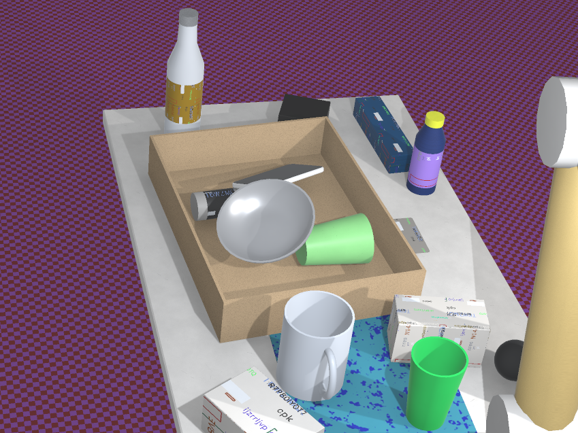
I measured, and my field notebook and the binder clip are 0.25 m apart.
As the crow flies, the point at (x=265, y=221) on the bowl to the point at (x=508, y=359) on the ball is 0.41 m.
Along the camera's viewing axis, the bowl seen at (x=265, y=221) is 1.81 m out.
